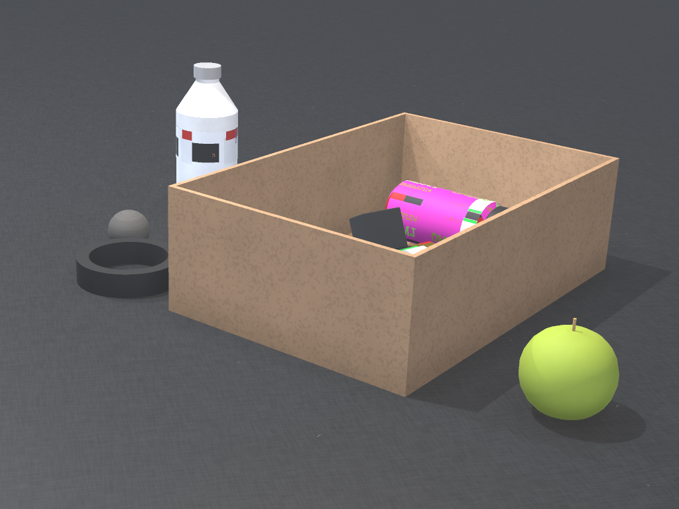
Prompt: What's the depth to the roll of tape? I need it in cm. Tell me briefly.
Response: The roll of tape sits 111.6 centimetres from the camera.

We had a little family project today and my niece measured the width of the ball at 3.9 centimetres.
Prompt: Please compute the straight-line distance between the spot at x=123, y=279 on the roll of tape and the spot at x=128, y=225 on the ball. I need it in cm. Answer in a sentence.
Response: Measured in 3D, the distance from the spot at x=123, y=279 on the roll of tape to the spot at x=128, y=225 on the ball is 11.1 centimetres.

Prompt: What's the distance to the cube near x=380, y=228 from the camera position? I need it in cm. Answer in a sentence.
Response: Along the camera's viewing axis, the cube near x=380, y=228 is 113.3 centimetres out.

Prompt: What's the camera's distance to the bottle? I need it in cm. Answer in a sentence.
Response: The distance from the camera to the bottle is 129.8 centimetres.

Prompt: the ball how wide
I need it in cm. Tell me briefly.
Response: The ball has a width of 3.9 centimetres.

